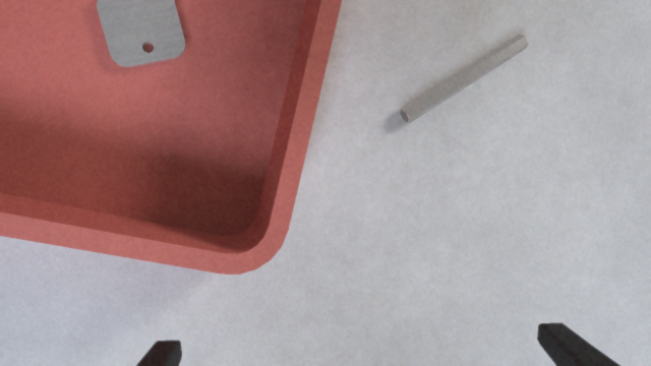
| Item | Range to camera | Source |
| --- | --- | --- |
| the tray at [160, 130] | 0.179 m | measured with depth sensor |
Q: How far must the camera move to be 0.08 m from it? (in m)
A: 0.099 m.
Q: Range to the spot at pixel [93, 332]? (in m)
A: 0.18 m.
